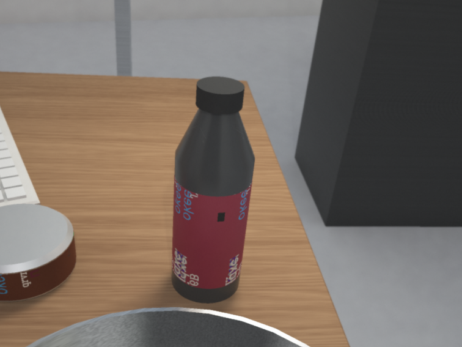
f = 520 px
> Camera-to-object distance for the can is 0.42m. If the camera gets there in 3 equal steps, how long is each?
0.14m
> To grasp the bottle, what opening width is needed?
0.06m
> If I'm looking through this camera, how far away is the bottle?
0.38m
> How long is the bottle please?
0.19m
